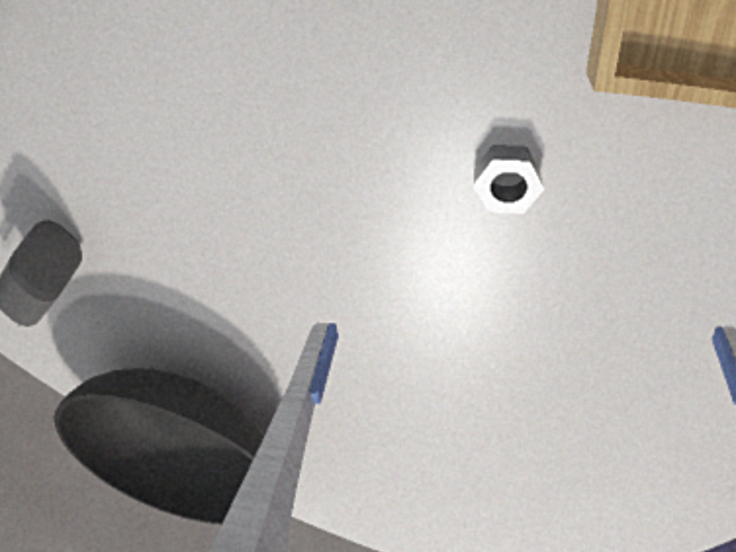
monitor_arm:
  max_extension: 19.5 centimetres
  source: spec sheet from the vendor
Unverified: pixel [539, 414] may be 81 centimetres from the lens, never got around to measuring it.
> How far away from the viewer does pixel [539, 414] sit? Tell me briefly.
Around 27.3 centimetres.
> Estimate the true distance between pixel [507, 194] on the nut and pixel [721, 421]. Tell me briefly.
I get 19.4 centimetres.
